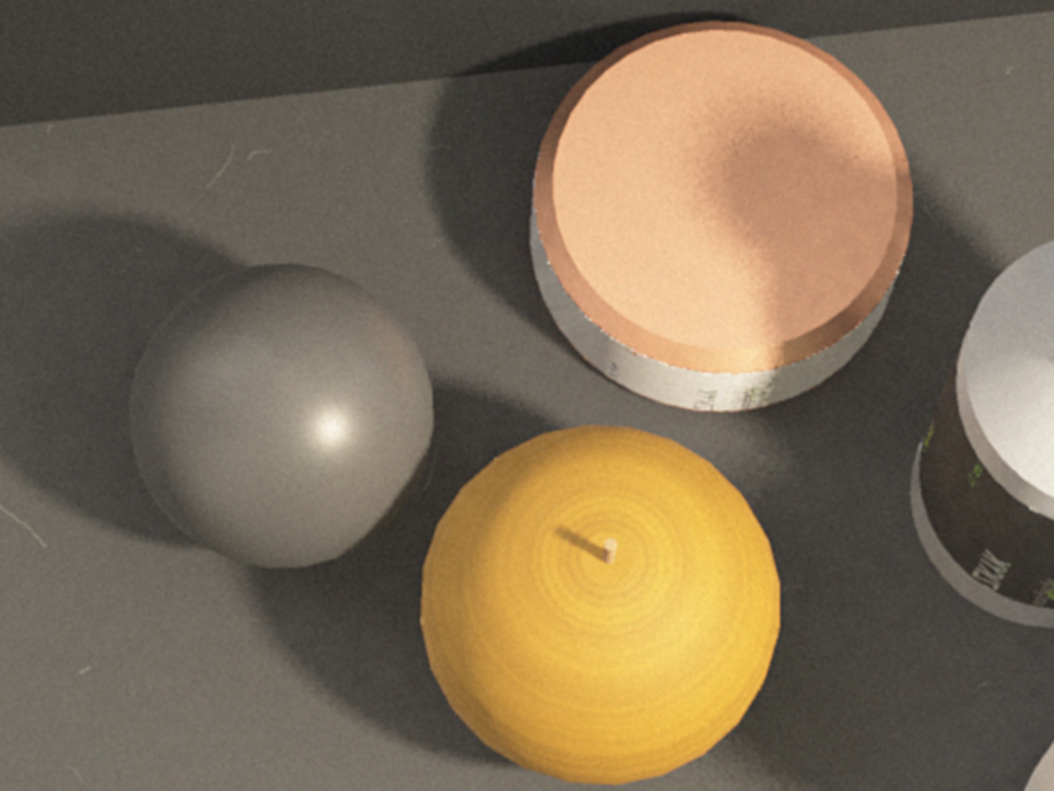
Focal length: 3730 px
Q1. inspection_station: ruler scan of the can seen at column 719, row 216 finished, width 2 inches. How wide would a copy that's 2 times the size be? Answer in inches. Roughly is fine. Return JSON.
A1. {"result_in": 4}

